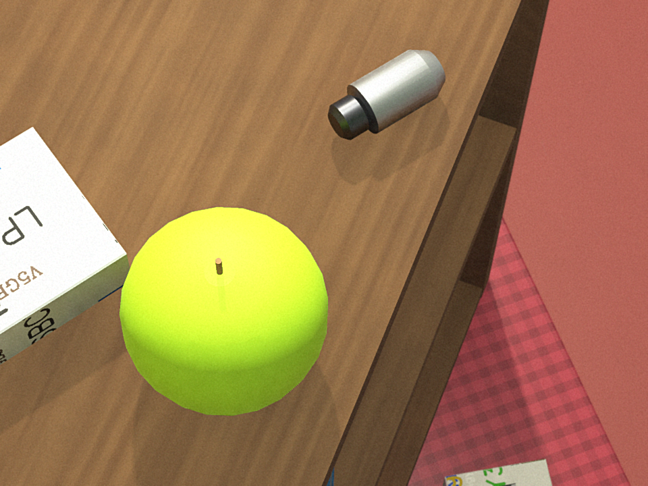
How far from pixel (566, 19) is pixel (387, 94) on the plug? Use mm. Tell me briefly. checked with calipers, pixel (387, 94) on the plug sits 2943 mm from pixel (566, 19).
From what you told me, 2943 mm.
